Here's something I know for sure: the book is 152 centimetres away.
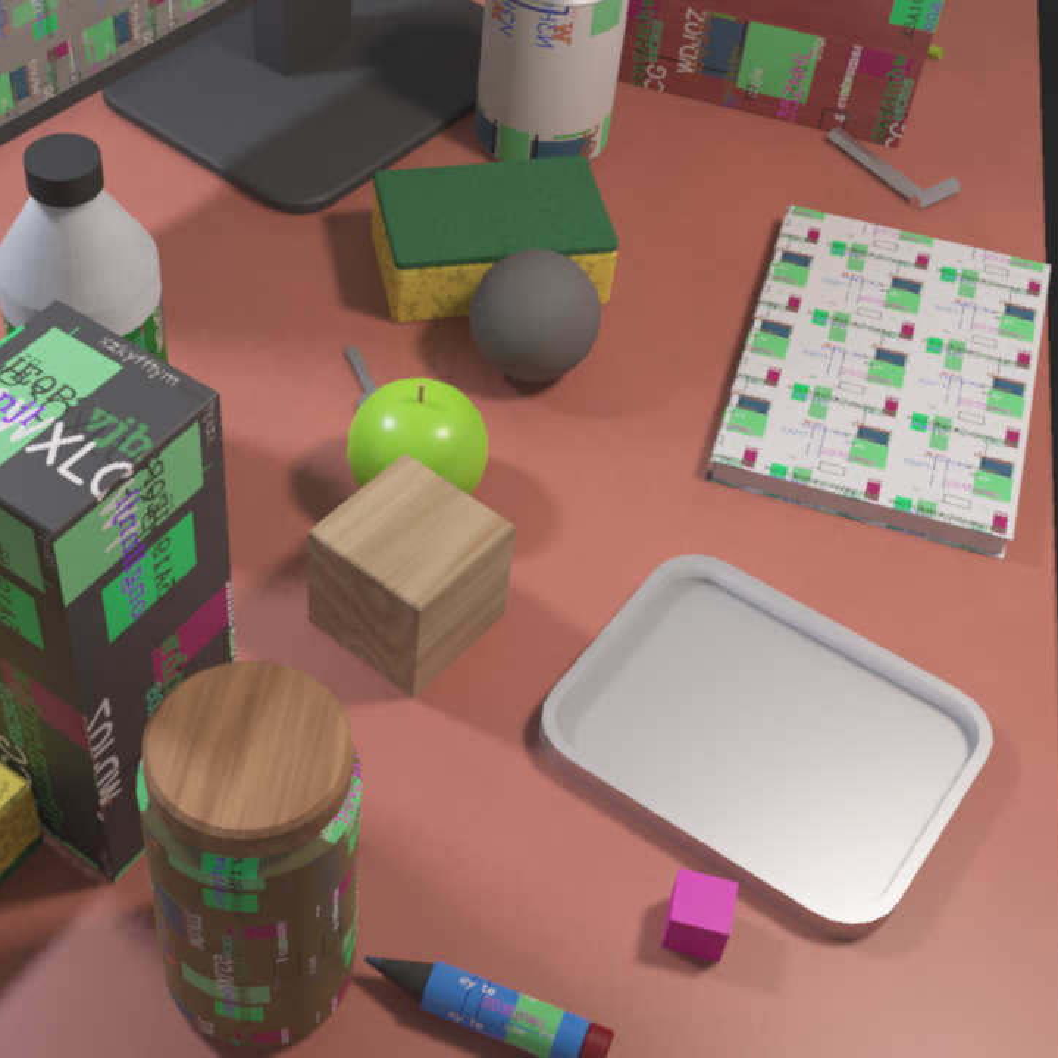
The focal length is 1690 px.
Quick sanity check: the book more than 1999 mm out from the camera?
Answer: nope
